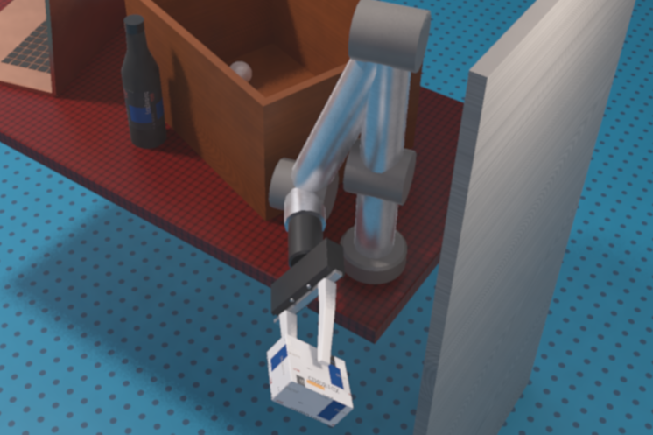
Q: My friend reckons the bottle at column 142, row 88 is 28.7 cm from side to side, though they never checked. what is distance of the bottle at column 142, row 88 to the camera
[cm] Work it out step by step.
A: True span ≈ 5.7 cm
Edges: (122, 84), (159, 79)
Span in the image = sqrt((159 - 122)^2 + (84 - 79)^2) = 37 px
Focal length ≈ 930 px
Distance from the camera = focal length * true span / span in the image = 930 * 5.7 / 37 = 143.3 cm
